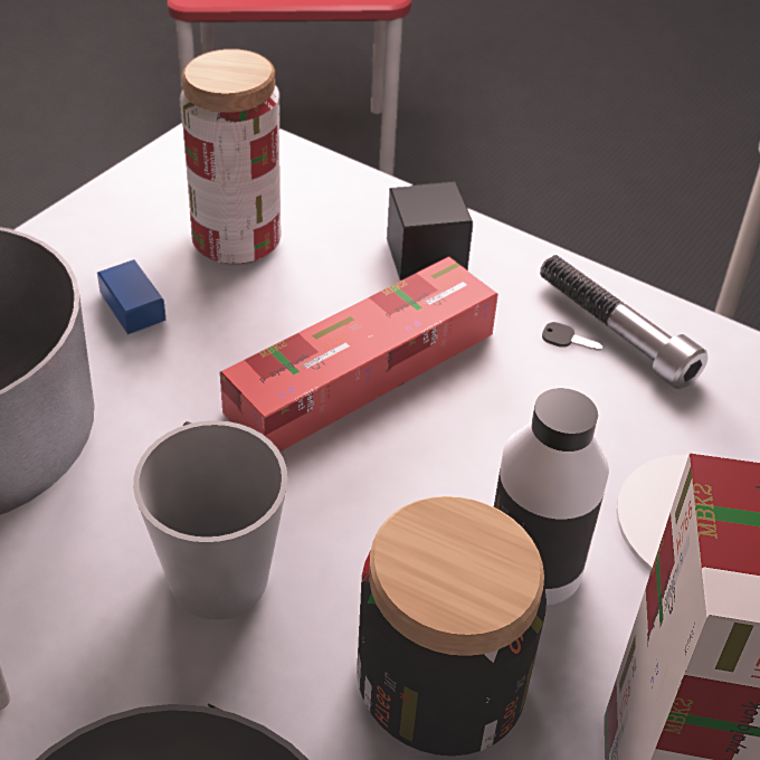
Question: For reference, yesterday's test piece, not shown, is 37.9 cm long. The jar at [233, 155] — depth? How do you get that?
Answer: Physical span ≈ 15.6 cm
Edge pixels: (228, 49), (232, 264)
Span in the image = √((232 - 228)² + (264 - 49)²) = 215 px
Focal length ≈ 1120 px
Depth = focal length · physical span / span in the image = 1120 · 15.6 / 215 = 81.3 cm
